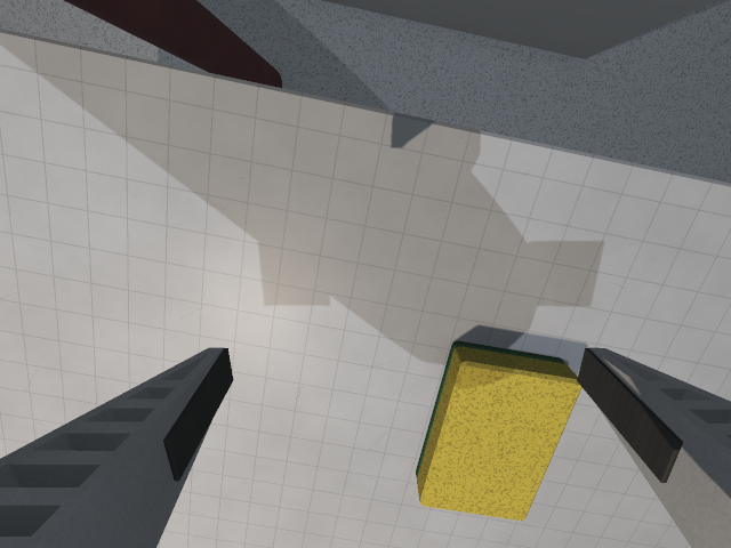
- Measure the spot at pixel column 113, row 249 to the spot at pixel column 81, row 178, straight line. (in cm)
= 4.2
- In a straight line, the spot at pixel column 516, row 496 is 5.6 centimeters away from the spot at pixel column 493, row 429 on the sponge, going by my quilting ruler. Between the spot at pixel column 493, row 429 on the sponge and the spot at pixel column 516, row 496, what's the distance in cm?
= 5.6
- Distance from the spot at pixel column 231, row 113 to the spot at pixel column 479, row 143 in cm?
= 13.2
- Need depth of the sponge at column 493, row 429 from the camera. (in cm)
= 21.9
